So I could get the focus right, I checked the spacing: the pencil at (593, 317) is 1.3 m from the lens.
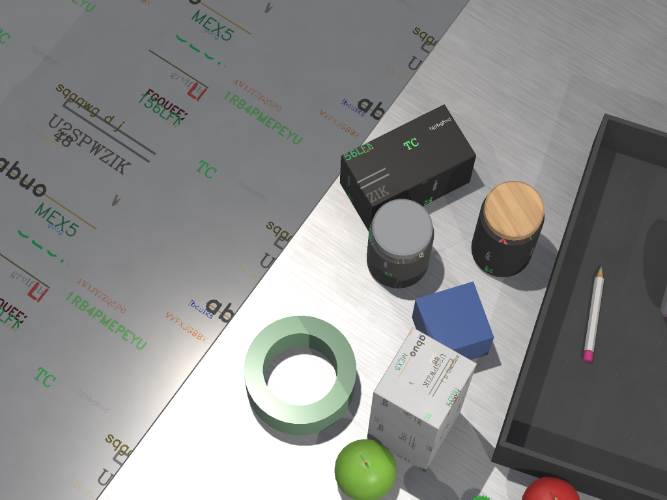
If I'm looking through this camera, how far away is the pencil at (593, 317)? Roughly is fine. 1.3 m
